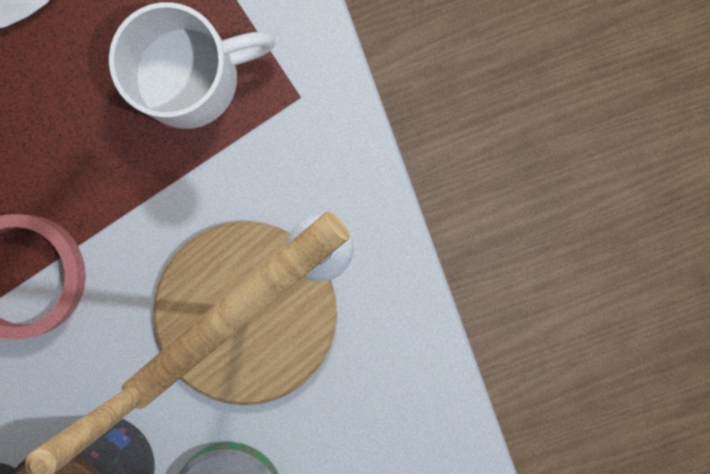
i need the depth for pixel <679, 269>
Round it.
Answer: Maybe 55 inches.
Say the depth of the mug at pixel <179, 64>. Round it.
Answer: The mug at pixel <179, 64> sits about 31 inches away.
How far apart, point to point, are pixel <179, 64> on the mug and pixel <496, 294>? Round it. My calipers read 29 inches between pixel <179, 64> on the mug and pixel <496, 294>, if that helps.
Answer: Based on your figure, 29 inches.
